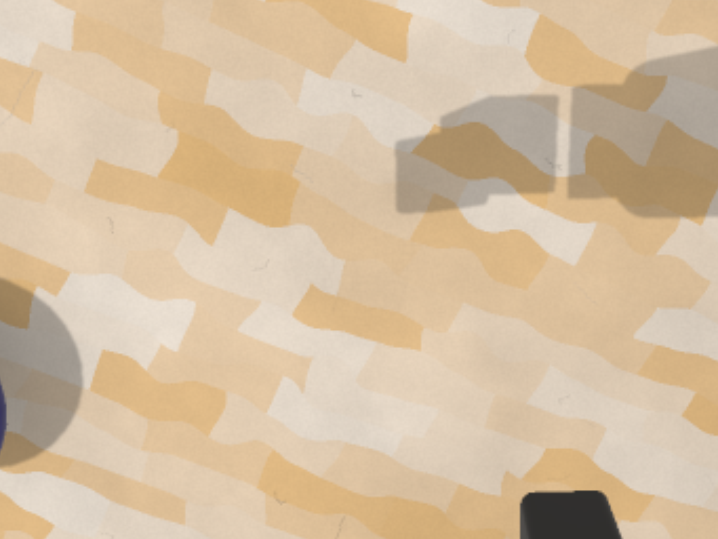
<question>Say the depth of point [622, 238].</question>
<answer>I'd estimate 23.3 cm.</answer>
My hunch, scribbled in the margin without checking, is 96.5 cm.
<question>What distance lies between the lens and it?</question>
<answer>23.3 cm.</answer>
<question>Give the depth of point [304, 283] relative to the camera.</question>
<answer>Close to 24.1 cm.</answer>
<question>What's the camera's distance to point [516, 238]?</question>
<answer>Point [516, 238] sits about 23.5 cm away.</answer>
